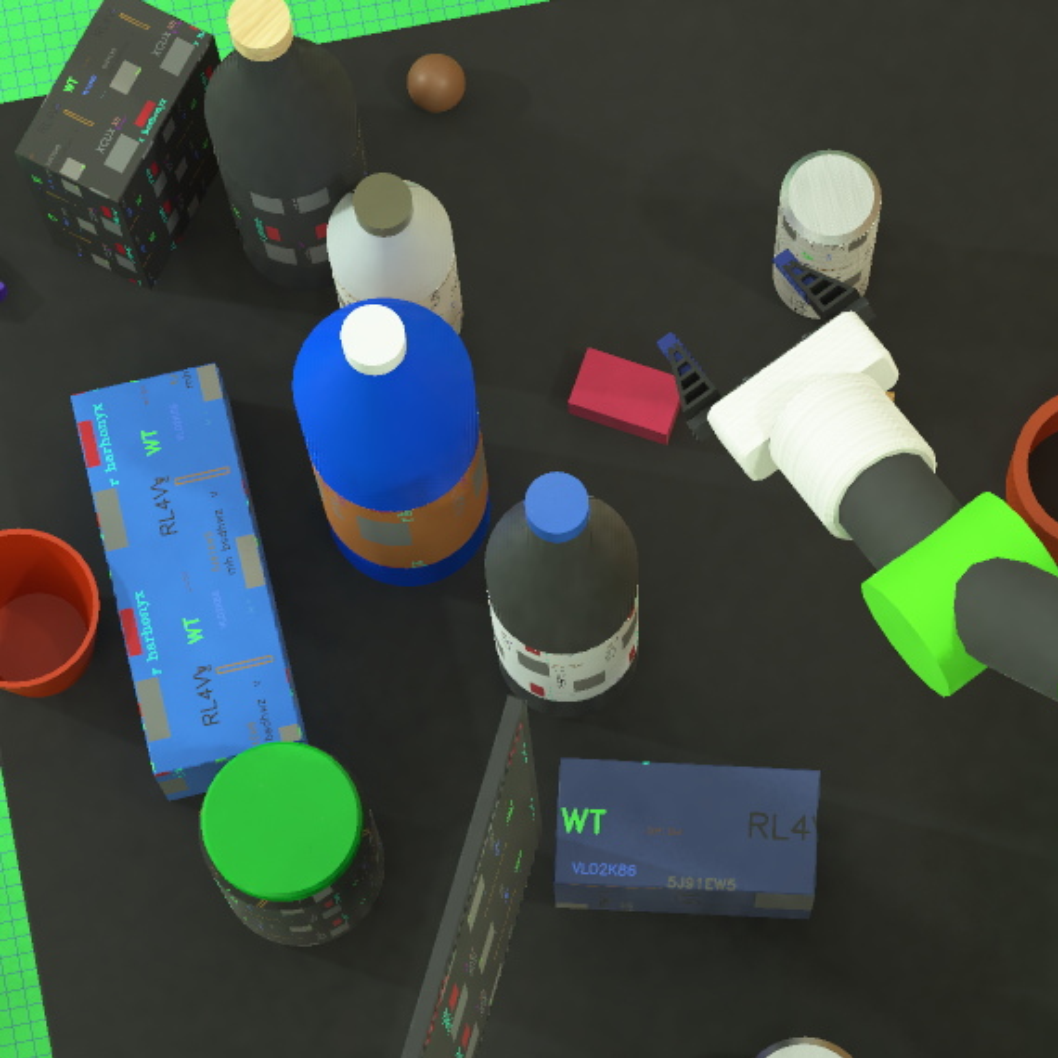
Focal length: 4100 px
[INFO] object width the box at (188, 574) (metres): 0.08
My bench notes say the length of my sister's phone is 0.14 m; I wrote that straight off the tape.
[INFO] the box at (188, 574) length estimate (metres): 0.21
